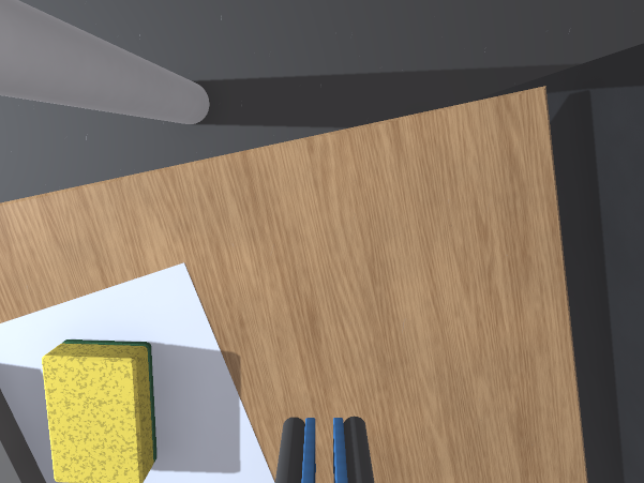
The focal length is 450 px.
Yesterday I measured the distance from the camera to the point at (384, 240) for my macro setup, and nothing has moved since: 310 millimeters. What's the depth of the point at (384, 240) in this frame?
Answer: 310 millimeters
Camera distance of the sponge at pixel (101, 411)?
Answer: 309 millimeters
